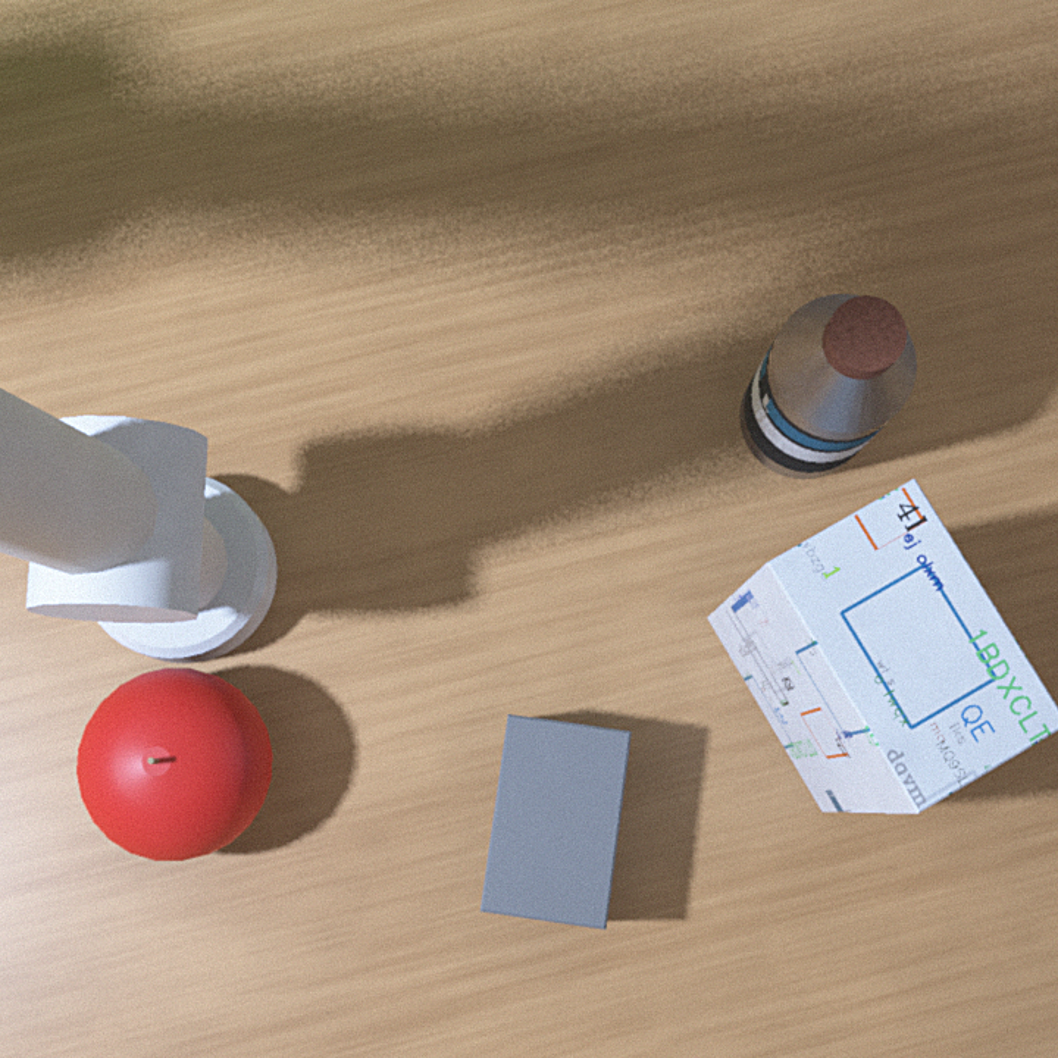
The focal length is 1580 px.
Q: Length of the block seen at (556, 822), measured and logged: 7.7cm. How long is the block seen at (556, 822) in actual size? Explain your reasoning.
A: Real span = 7.7 cm (as stated)
No estimate is needed, so the answer is 7.7 cm.
